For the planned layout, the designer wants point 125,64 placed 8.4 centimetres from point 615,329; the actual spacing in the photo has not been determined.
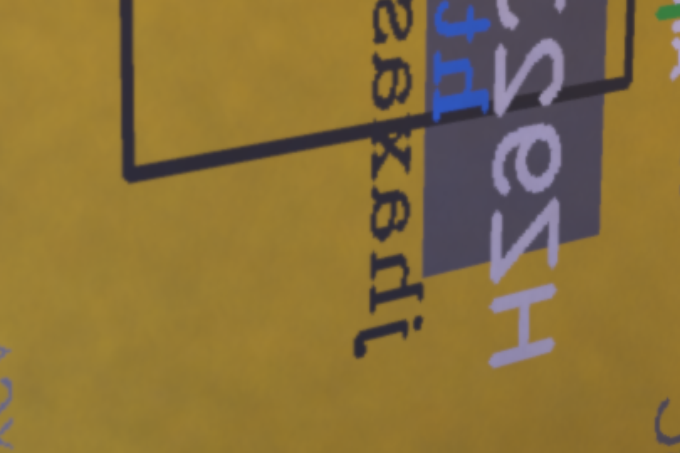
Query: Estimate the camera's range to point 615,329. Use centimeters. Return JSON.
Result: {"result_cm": 23.5}
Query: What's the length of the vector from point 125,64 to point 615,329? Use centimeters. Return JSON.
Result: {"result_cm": 6.7}
